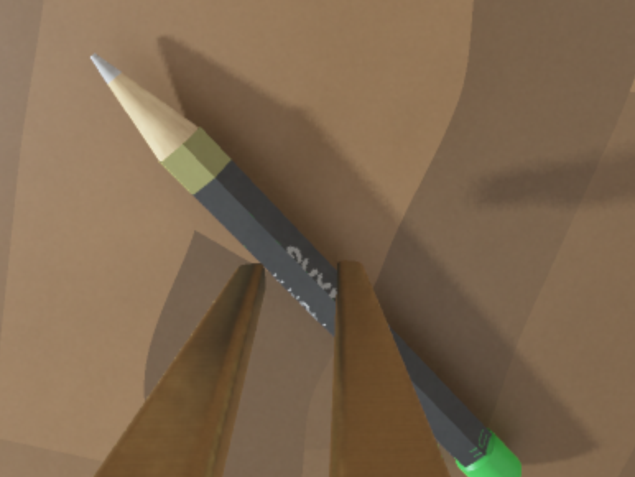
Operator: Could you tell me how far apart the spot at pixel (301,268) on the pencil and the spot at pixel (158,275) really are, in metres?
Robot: 0.033
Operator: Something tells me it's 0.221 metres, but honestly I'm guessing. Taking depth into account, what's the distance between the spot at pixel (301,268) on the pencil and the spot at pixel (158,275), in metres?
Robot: 0.033
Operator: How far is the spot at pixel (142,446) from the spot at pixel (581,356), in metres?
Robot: 0.098
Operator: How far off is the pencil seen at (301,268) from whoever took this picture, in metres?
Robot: 0.119
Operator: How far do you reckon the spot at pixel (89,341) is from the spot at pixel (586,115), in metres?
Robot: 0.111
